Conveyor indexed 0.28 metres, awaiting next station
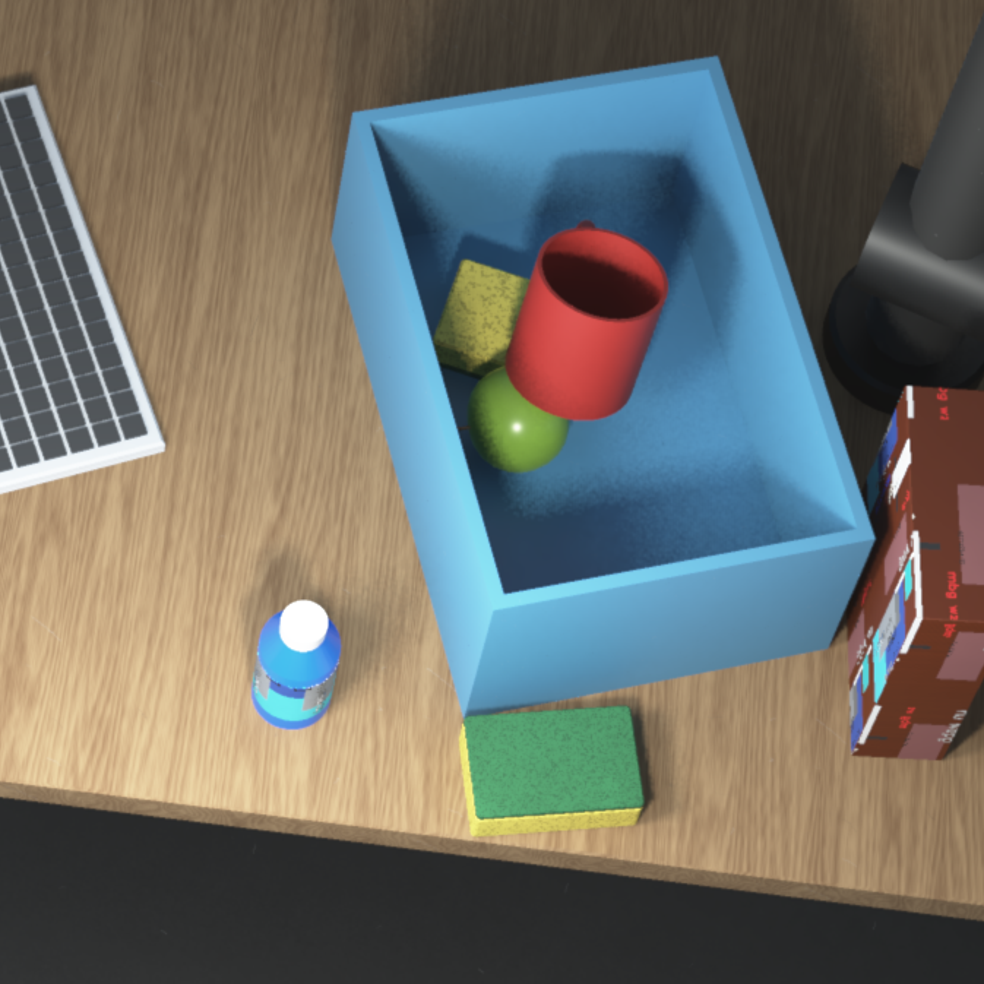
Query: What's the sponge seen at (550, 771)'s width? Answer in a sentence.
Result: I'd put it at 0.08 metres.
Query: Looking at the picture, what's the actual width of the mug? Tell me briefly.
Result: About 0.09 metres across.
